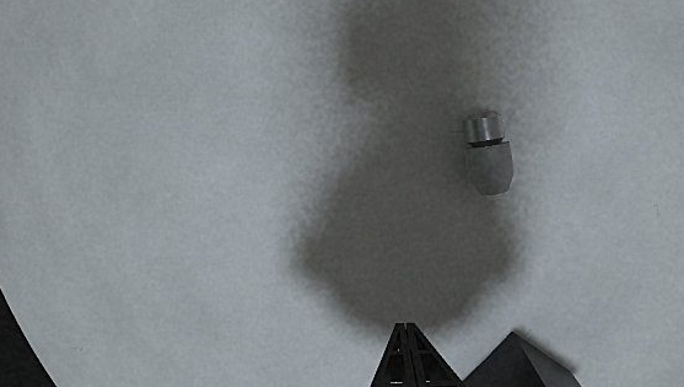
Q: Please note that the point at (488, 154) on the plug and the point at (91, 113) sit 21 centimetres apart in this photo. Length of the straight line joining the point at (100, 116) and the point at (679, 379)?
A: 41.1 centimetres
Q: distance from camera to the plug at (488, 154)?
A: 13.5 centimetres
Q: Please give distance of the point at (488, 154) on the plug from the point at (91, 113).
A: 21 centimetres
